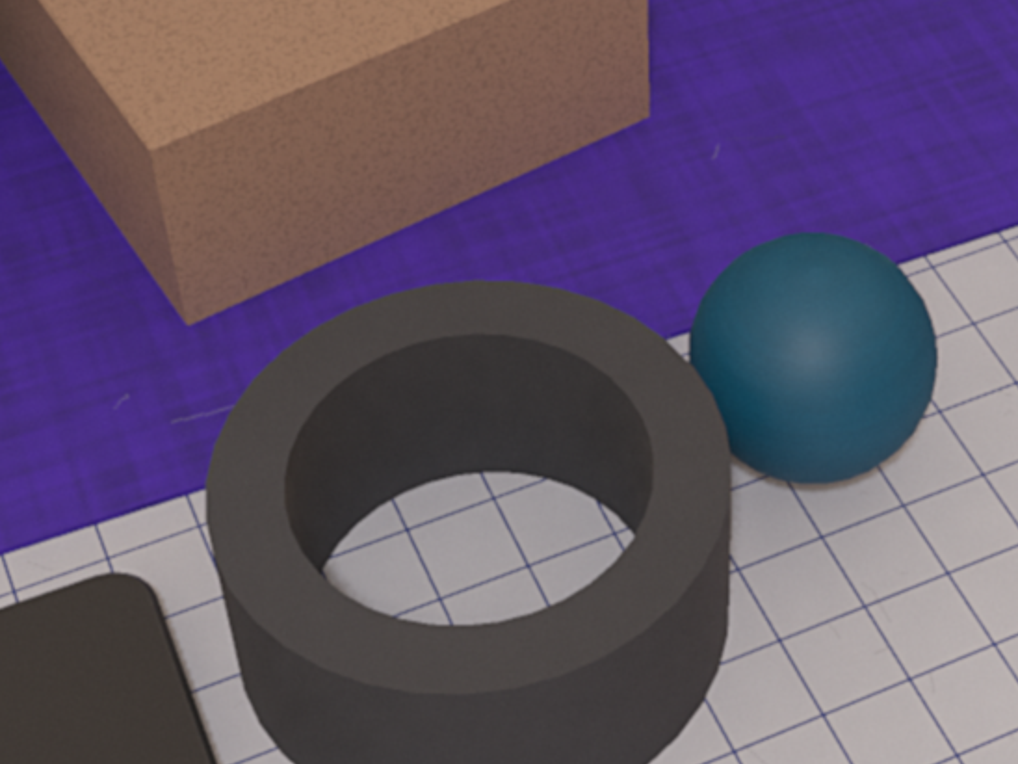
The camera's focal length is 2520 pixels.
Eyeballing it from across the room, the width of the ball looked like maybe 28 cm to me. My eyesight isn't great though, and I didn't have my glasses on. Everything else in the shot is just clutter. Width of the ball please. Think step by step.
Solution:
Depth: about 55.2 cm
Opposite edges: (716, 403), (926, 305)
Apparent size = sqrt((926 - 716)^2 + (403 - 305)^2) = 232 px
Actual size = depth * apparent size / focal length = 55.2 * 232 / 2520 = 5.1 cm
